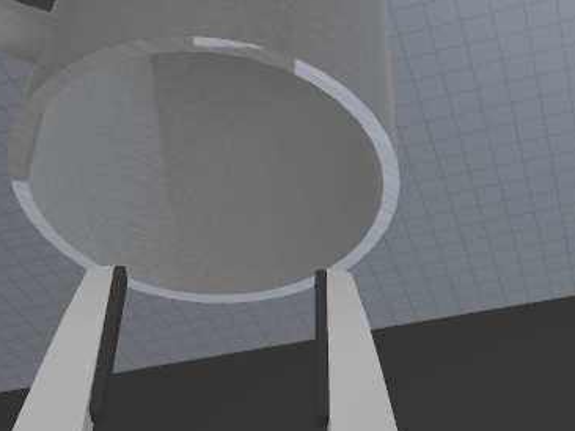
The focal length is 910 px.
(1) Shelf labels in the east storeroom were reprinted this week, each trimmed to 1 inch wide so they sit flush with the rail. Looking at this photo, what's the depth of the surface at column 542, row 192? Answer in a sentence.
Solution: The distance between the lens and the surface at column 542, row 192 is 11.9 inches.
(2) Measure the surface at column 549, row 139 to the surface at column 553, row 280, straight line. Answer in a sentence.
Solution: Measured in 3D, the distance from the surface at column 549, row 139 to the surface at column 553, row 280 is 3 inches.
